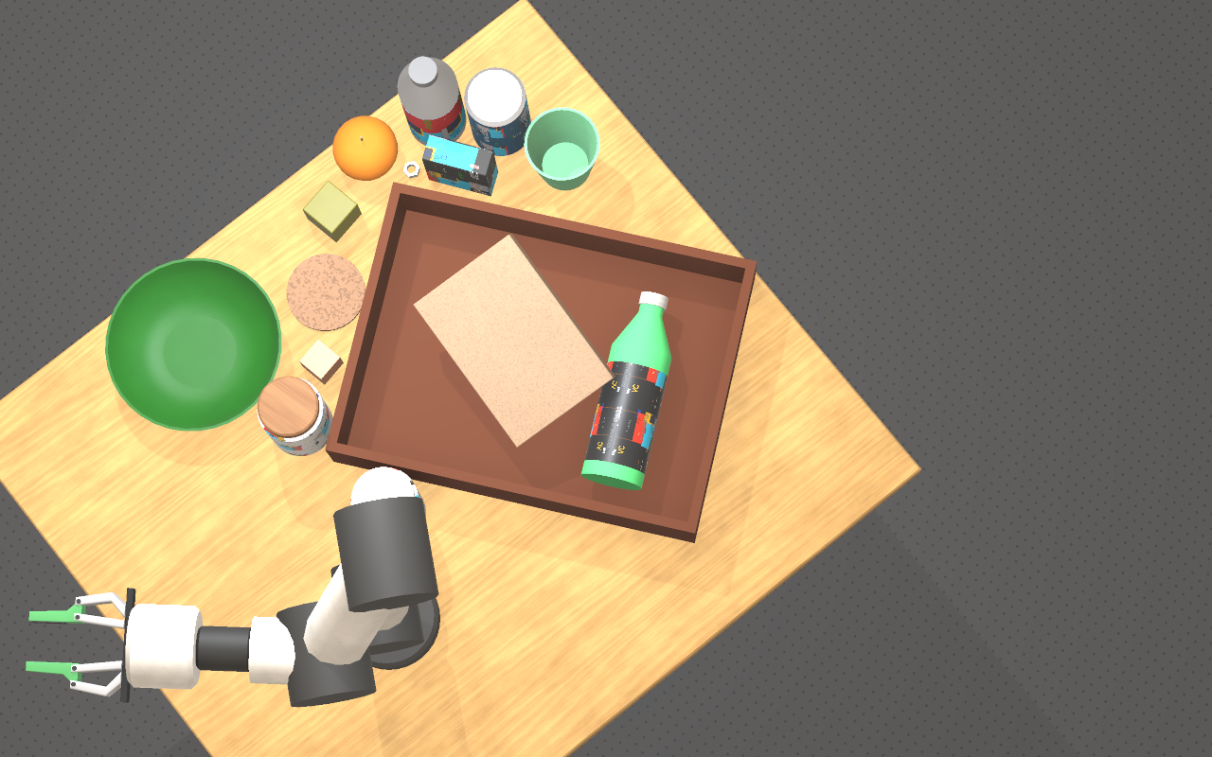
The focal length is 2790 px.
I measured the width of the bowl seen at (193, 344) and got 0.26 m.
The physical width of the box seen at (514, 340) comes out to 0.18 m.
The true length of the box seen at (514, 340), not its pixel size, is 0.25 m.
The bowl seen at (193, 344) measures 0.26 m across.
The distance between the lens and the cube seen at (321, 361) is 4.11 m.
